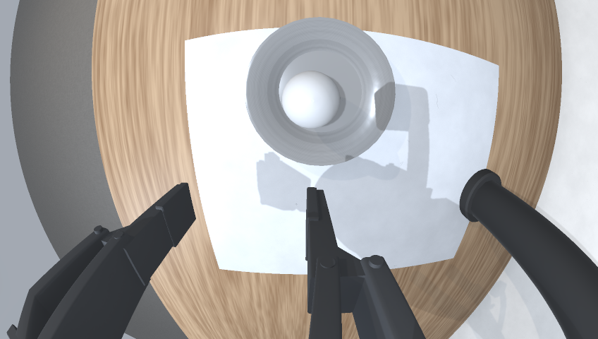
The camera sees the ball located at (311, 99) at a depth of 17.5 centimetres.
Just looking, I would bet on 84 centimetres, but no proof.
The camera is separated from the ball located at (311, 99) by 17.5 centimetres.
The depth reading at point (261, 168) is 26.4 centimetres.
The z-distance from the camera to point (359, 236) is 29.9 centimetres.
